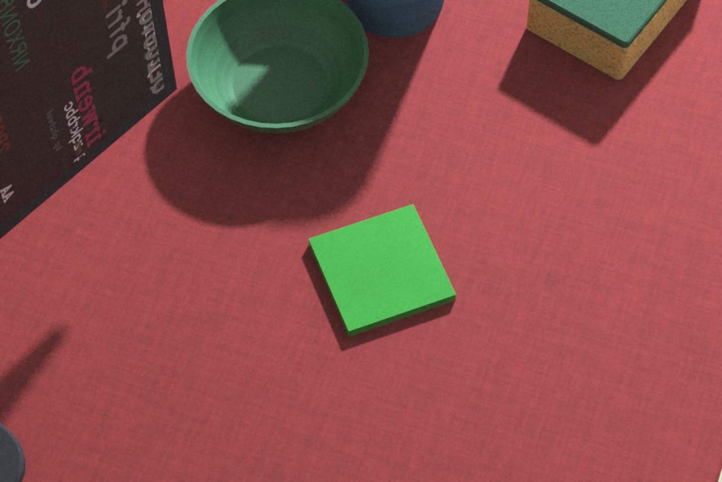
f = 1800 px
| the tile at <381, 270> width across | 2.6 inches |
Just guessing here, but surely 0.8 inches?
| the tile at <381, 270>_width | 2.6 inches |
